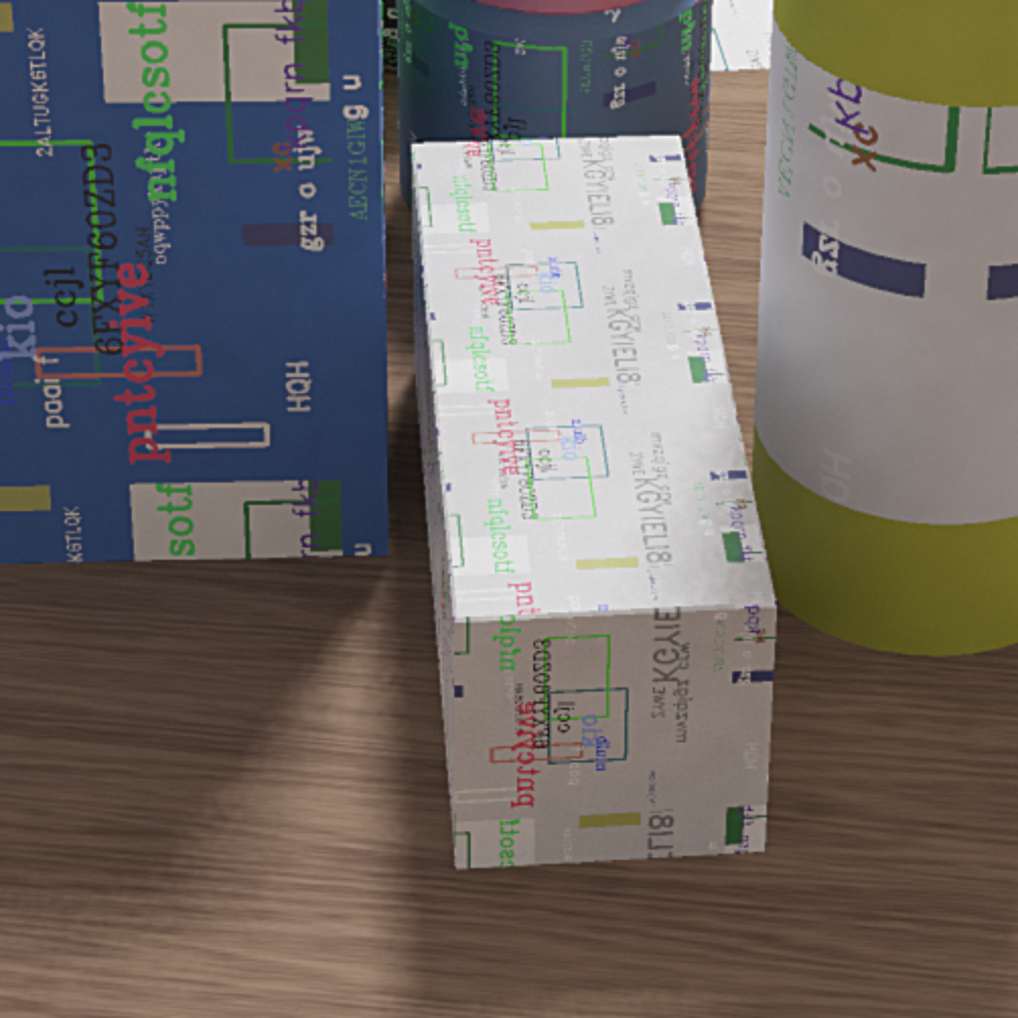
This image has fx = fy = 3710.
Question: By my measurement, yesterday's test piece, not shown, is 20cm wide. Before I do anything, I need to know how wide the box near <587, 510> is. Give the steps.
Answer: Distance: about 84.3 cm
Endpoints: (426, 511), (751, 484)
Apparent size = sqrt((751 - 426)^2 + (511 - 484)^2) = 326 px
True size = distance * apparent size / focal length = 84.3 * 326 / 3710 = 7.4 cm
